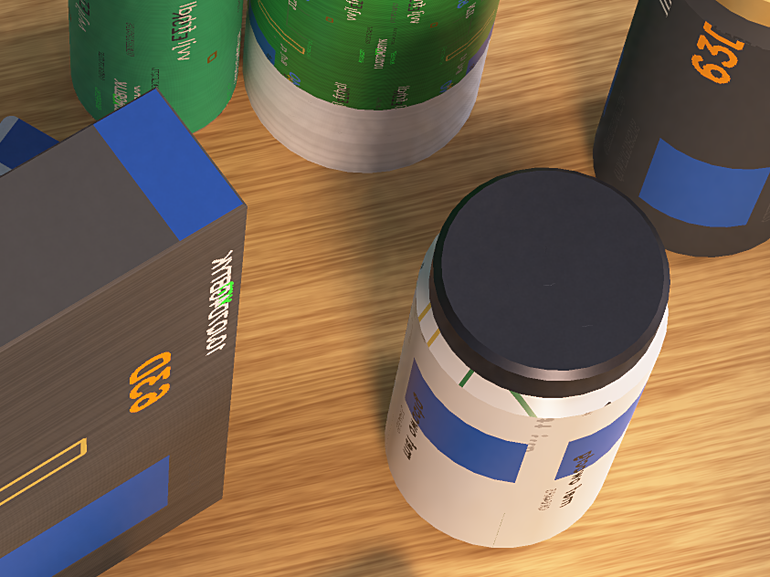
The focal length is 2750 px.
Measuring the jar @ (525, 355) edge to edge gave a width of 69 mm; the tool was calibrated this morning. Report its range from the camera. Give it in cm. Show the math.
Physical span = 6.9 cm (your figure)
Edges: (408, 319), (639, 396)
Apparent span = √((639 - 408)² + (396 - 319)²) = 243 px
Depth = focal length · physical span / apparent span = 2750 · 6.9 / 243 = 78.1 cm
